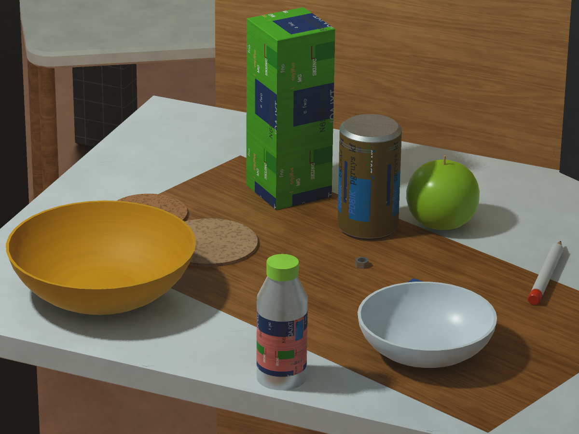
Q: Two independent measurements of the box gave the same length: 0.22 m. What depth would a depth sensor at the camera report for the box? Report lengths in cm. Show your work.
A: Actual size ≈ 22.0 cm (as stated)
Edge pixels: (290, 9), (290, 206)
Size in the image = 206 - 9 = 197 px
Focal length ≈ 2300 px
Depth = focal length × actual size / size in the image = 2300 × 22.0 / 197 = 256.9 cm
